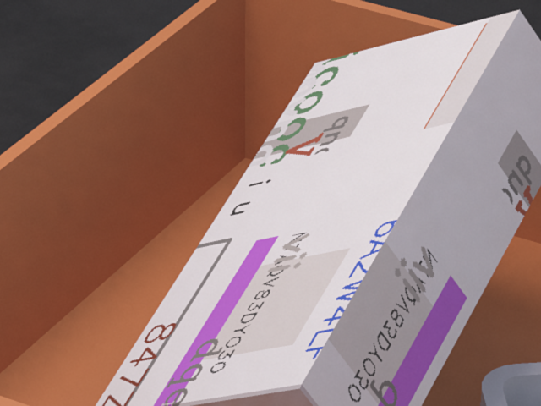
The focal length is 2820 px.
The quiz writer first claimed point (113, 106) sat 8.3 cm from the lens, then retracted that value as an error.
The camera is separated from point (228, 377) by 78.9 cm.
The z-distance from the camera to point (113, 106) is 91.7 cm.
